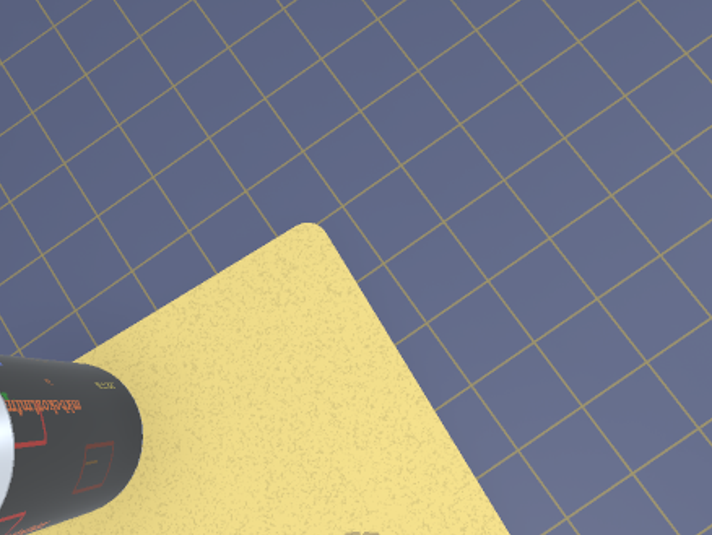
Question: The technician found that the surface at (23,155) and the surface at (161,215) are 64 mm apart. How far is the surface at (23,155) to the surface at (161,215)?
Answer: 64 mm.

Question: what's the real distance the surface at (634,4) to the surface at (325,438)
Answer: 194 mm.

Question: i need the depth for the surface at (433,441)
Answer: 273 mm.

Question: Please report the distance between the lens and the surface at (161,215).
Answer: 295 mm.

